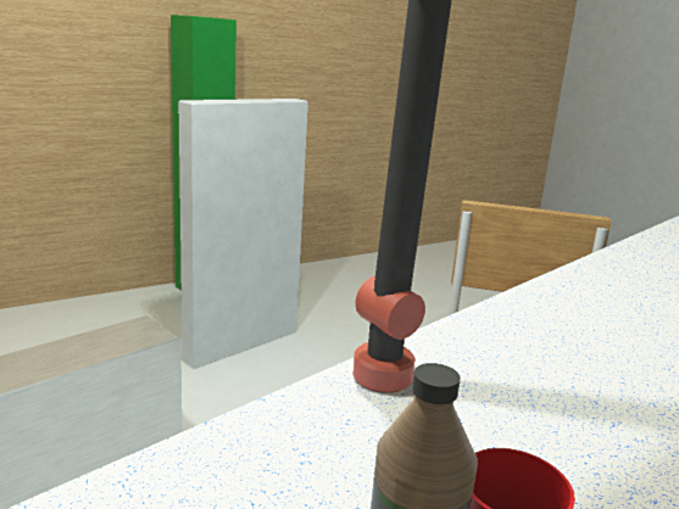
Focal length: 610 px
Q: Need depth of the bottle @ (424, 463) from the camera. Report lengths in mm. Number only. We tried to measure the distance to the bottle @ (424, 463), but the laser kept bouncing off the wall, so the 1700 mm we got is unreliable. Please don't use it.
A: 390
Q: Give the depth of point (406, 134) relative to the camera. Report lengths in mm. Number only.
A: 661
